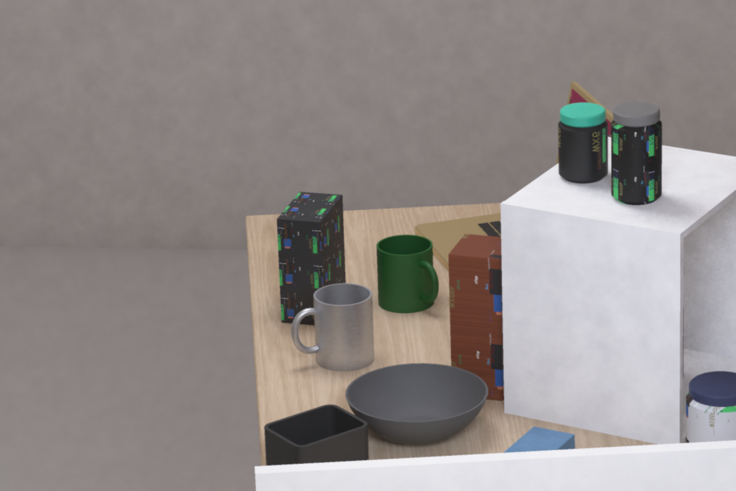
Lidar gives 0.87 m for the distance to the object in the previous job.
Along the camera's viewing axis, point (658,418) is 4.24 m out.
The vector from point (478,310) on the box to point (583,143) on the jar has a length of 0.27 m.
